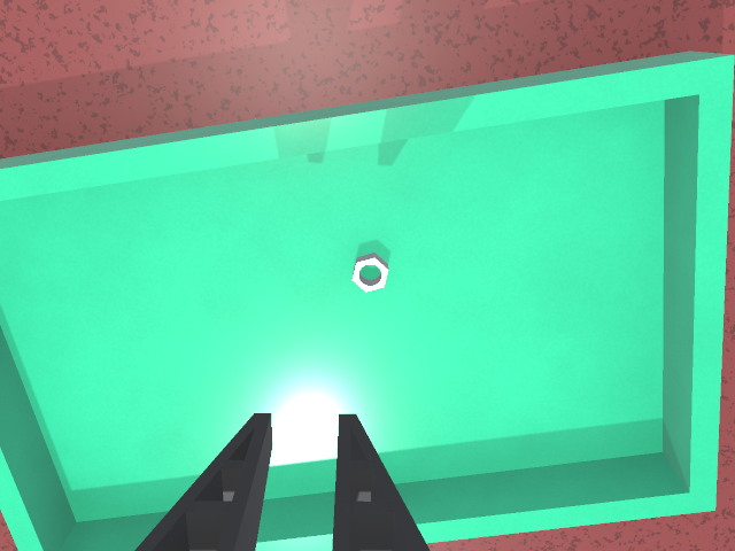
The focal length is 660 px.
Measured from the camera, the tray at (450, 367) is 20.9 cm away.
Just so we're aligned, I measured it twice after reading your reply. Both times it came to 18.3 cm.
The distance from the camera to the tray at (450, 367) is 18.3 cm.
